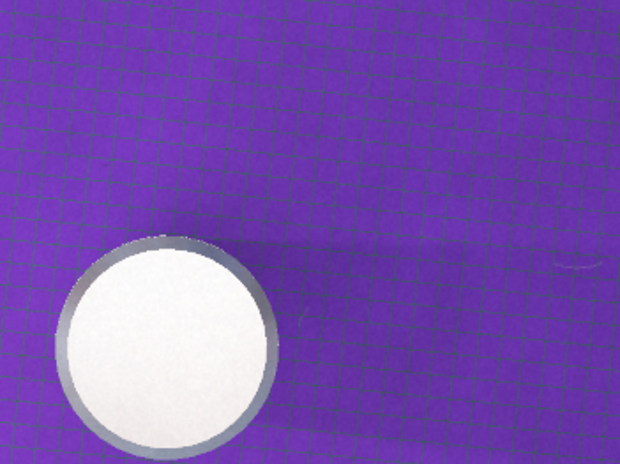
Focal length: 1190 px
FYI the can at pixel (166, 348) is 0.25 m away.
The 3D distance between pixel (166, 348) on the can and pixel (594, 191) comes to 0.156 m.
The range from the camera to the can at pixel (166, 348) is 0.25 m.
